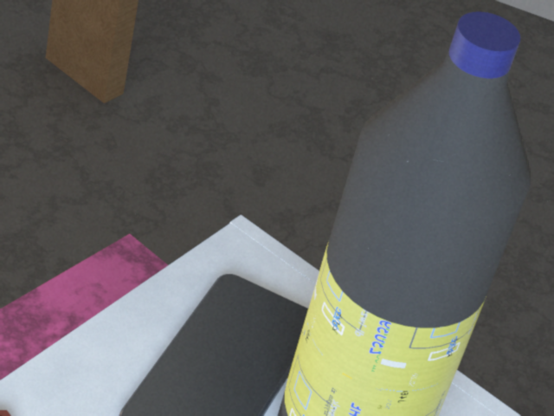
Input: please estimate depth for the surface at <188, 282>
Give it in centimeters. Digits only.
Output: 102.2
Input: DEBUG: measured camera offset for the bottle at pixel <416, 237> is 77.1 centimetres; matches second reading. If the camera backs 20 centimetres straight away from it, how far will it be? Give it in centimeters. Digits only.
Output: 97.1
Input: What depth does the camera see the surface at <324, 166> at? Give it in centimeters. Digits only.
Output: 307.5
